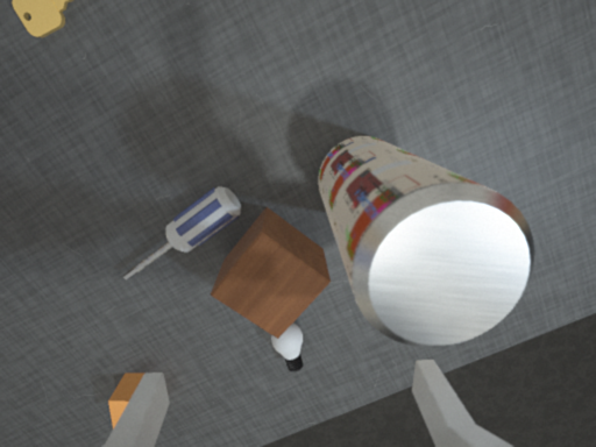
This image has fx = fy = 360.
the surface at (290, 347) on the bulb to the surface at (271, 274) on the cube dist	0.074 meters
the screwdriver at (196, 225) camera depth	0.211 meters
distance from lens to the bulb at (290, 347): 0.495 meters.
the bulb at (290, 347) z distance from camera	0.495 meters
